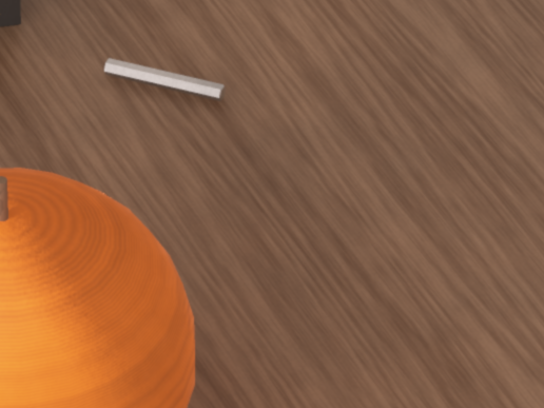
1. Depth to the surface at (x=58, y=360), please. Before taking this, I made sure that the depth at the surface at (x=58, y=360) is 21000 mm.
It looks closer to 823 mm, so I'd double-check that 21000 mm.
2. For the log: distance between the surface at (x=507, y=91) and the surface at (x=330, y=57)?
Around 46 mm, point to point.
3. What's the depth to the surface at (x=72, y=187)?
Looks like 855 mm.
